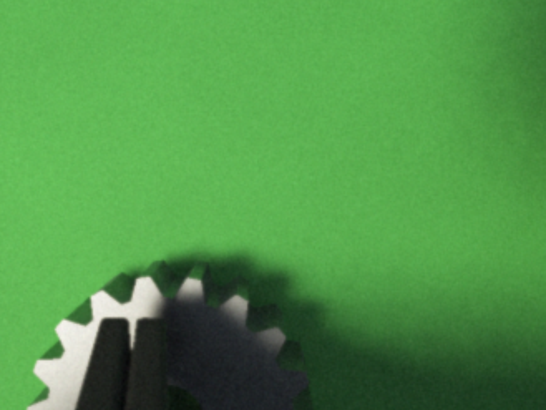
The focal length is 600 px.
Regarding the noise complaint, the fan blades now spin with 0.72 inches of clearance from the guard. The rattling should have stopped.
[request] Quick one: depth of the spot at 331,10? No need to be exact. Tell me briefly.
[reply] Somewhere near 5 inches.
